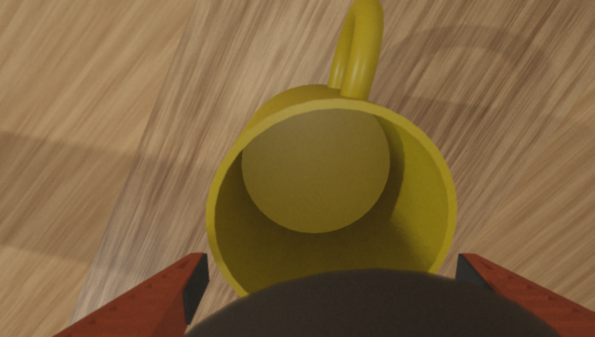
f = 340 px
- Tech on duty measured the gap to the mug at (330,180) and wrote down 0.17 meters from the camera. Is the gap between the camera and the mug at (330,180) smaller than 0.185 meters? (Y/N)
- Y.
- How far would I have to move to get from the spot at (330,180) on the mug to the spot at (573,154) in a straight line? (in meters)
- 0.124 meters.
